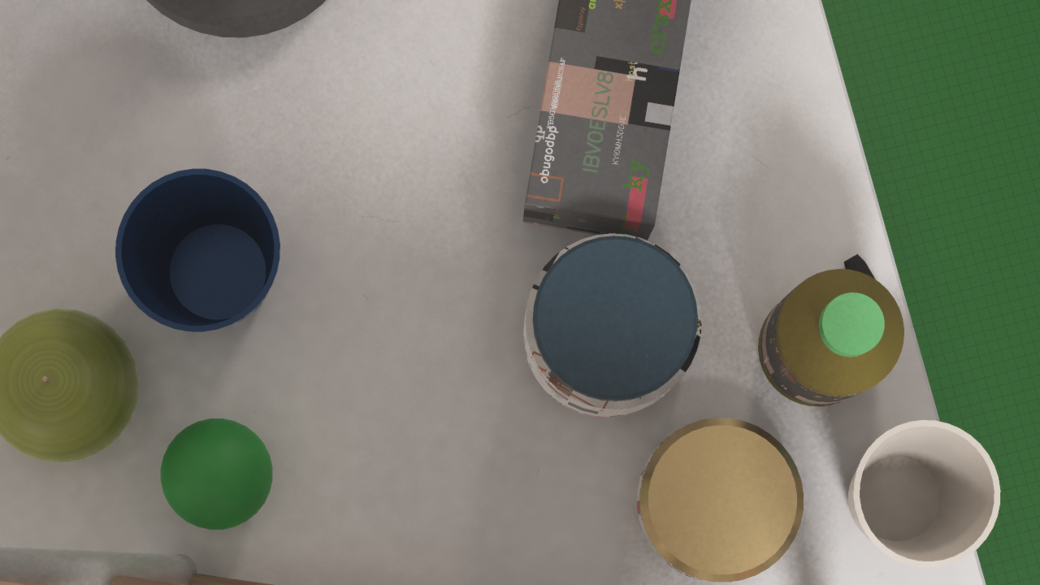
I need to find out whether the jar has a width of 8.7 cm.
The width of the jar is 9.8 cm.
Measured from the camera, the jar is 122.6 cm away.
